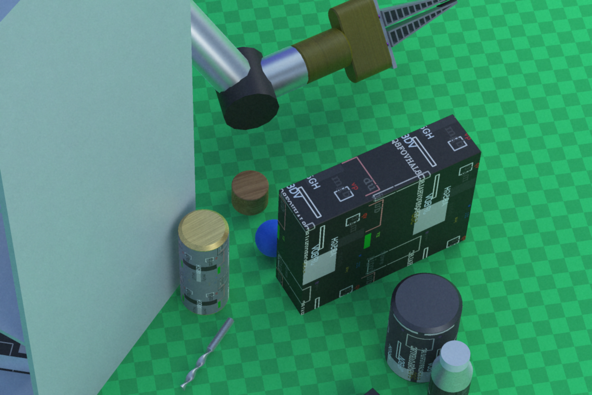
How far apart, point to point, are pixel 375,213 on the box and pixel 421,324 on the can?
0.4 ft
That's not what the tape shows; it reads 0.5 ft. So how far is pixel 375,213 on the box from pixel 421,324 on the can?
0.5 ft
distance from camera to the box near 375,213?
7.6 ft
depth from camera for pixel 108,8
6.1 ft
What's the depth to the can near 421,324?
7.4 ft
